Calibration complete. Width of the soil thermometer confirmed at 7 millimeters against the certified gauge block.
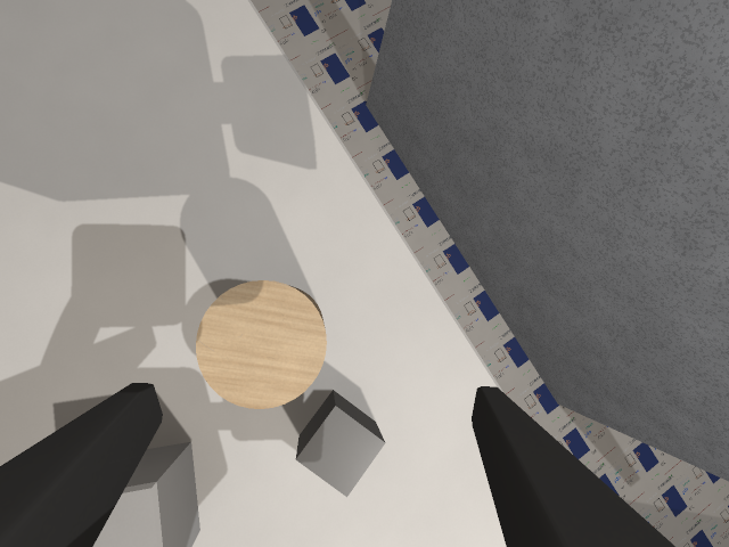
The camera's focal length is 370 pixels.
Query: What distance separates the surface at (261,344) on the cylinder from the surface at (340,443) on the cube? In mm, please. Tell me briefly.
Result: approx 69 millimeters
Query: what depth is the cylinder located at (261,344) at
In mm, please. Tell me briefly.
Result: The camera is 121 millimeters from the cylinder located at (261,344).
